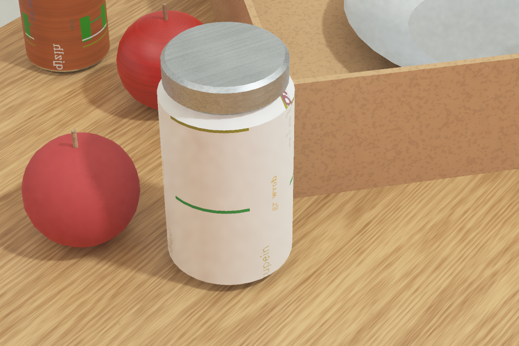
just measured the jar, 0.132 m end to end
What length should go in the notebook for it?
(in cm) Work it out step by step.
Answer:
Physical span = 13.2 cm (given)
No estimate is needed, so the answer is 13.2 cm.
